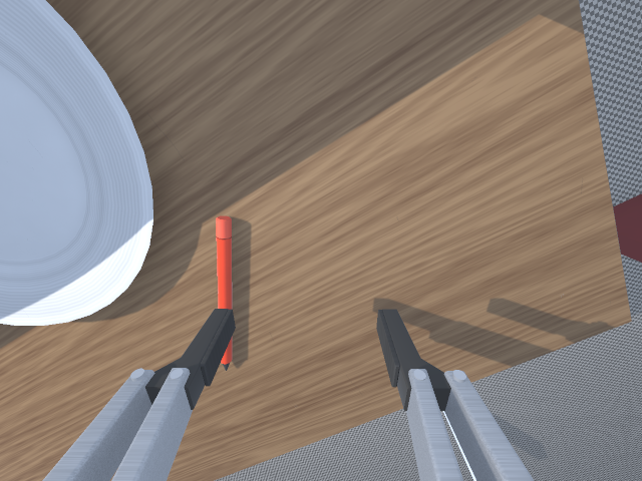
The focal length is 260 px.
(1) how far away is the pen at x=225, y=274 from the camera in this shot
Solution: 7.7 inches.
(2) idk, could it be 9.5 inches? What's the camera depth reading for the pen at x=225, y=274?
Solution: 7.7 inches.
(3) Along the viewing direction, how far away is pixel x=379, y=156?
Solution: 6.8 inches.
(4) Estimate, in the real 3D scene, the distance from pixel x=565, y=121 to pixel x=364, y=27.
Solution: 5.5 inches.
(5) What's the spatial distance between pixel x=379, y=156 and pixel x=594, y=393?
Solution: 94.7 inches.
